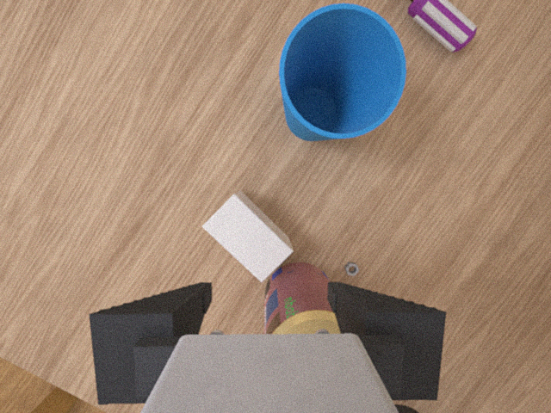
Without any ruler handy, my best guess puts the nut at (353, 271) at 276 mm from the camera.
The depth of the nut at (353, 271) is 288 mm.
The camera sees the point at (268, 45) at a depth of 259 mm.
